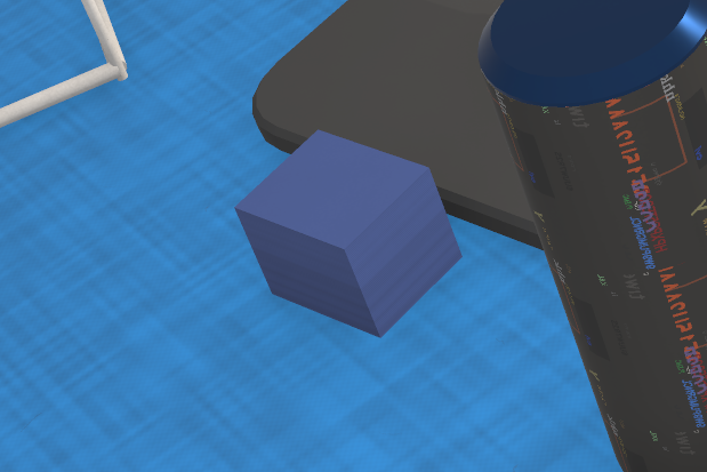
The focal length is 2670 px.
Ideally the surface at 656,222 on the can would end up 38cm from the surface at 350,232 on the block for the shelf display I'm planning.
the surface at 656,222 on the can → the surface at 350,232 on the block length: 14.6cm
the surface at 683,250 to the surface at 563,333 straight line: 12.2cm
